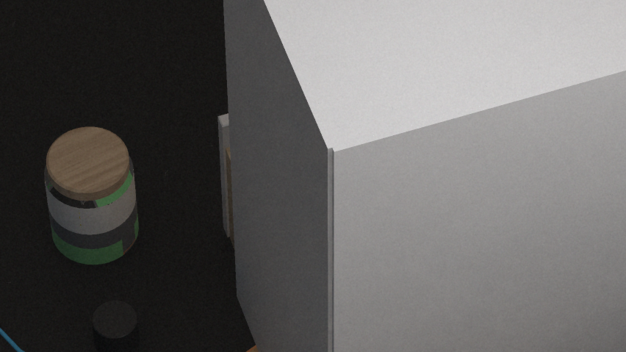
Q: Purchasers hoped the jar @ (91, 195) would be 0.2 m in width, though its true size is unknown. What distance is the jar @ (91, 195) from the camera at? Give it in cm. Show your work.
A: True span ≈ 7.5 cm
Edge pixels: (47, 199), (135, 191)
Apparent span = sqrt((135 - 47)^2 + (199 - 191)^2) = 88 px
Focal length ≈ 2910 px
Depth = focal length * true span / apparent span = 2910 * 7.5 / 88 = 248.0 cm
